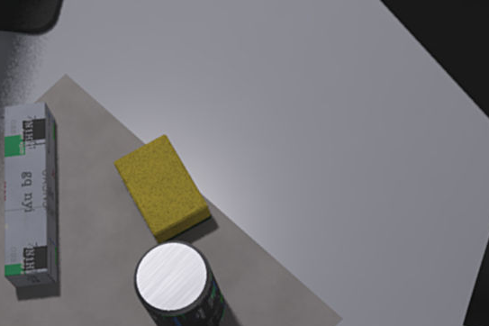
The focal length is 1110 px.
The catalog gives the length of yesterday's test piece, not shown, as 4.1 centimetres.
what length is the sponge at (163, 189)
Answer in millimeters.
102mm
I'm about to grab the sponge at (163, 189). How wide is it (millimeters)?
64mm
